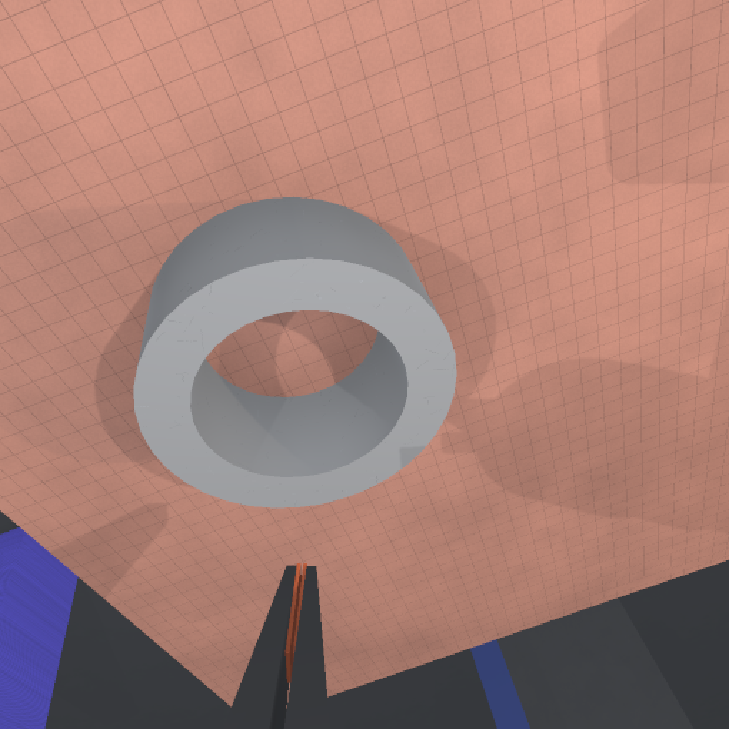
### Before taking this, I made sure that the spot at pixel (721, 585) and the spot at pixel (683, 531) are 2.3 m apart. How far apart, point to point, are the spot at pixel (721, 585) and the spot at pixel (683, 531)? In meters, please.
Based on your figure, 2.3 m.

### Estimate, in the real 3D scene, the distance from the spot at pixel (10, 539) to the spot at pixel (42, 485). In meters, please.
It comes to 1.34 m.

